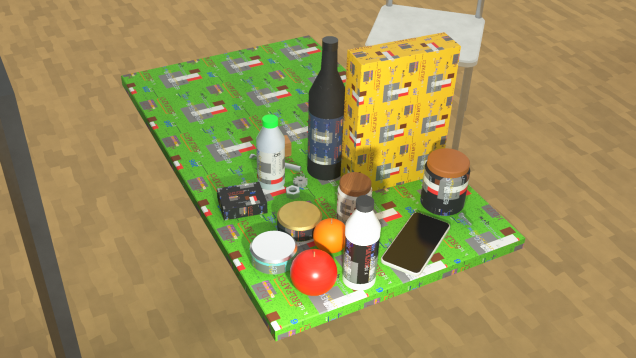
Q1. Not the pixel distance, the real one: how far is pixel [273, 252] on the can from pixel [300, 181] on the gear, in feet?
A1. 0.8 ft.

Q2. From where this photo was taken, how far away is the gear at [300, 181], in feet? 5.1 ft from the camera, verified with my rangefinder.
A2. 5.1 ft.

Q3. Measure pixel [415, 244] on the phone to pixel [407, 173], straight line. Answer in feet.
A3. 0.6 ft.

